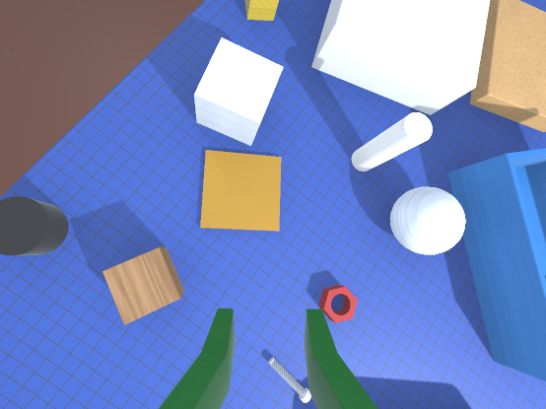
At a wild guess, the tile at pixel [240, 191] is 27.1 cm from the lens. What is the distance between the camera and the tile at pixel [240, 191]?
25.9 cm
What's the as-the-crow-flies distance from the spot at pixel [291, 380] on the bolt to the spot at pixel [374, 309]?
9 cm
